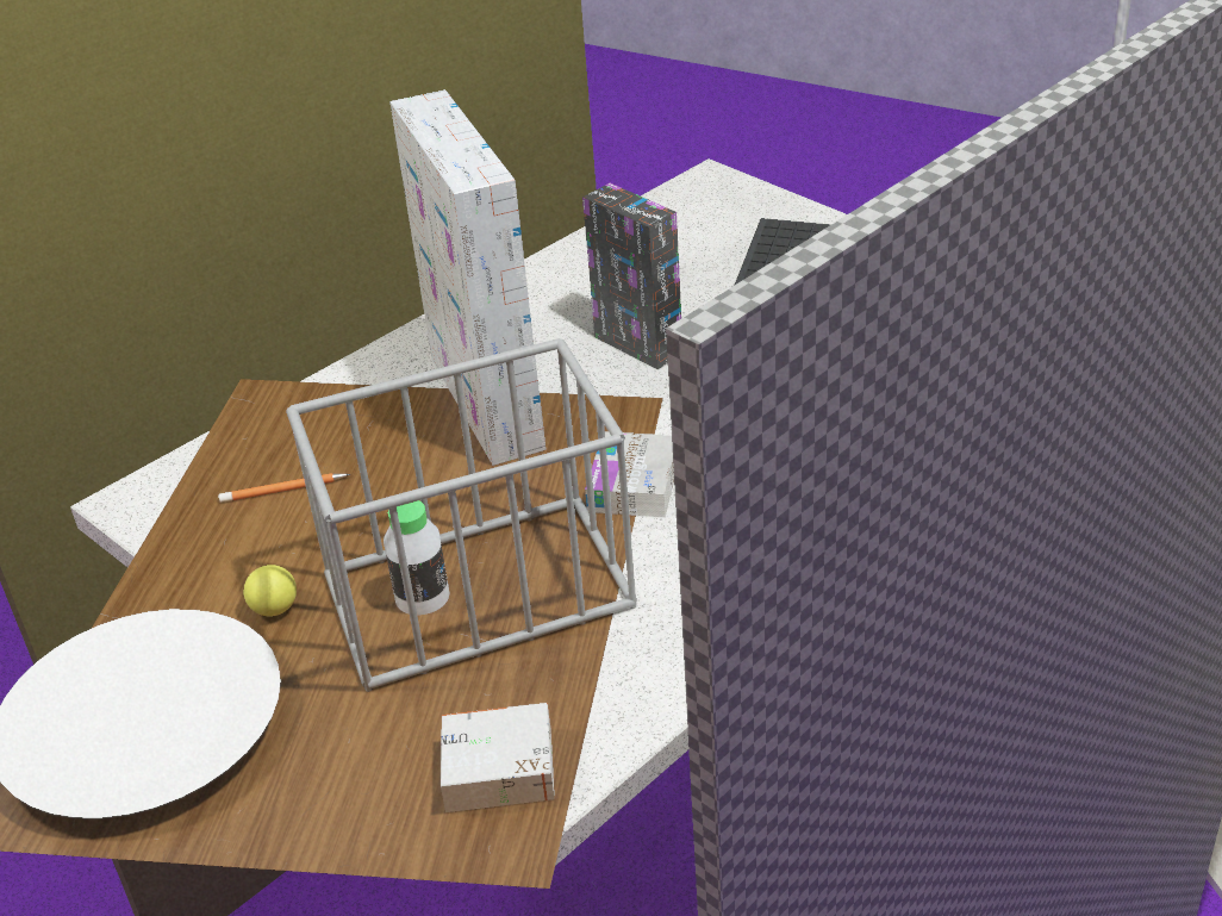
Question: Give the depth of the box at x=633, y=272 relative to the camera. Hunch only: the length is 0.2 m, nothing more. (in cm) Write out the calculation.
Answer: Physical size ≈ 17.9 cm
Edges: (628, 190), (643, 361)
Apparent size = √((643 - 628)² + (361 - 190)²) = 172 px
Focal length ≈ 1590 px
Distance from the camera = focal length × physical size / apparent size = 1590 × 17.9 / 172 = 165.5 cm
